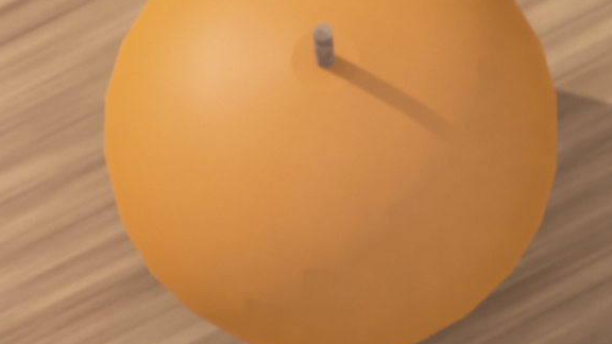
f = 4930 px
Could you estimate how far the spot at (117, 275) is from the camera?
I'd say 69.1 centimeters.
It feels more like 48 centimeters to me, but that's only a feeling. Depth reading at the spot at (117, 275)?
Close to 69.1 centimeters.
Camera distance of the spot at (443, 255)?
Estimated at 64.5 centimeters.
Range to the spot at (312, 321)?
It's 64.9 centimeters away.
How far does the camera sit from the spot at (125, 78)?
It's about 65.5 centimeters away.
